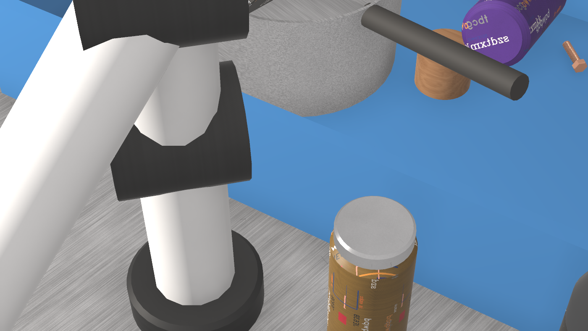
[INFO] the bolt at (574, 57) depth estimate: 0.97m
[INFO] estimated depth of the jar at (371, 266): 0.66m
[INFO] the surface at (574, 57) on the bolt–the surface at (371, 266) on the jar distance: 0.42m
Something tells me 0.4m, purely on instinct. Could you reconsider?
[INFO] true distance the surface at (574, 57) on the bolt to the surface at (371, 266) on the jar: 0.42m
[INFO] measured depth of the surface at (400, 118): 0.93m
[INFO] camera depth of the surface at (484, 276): 0.75m
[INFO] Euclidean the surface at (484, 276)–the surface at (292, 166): 0.17m
